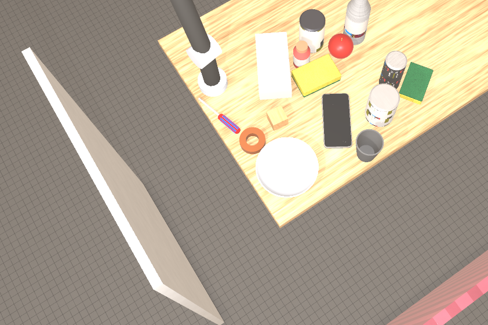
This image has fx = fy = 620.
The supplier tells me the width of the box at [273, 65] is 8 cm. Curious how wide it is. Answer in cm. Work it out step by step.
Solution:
Actual size ≈ 8.0 cm, as given
No estimate is needed, so the answer is 8.0 cm.
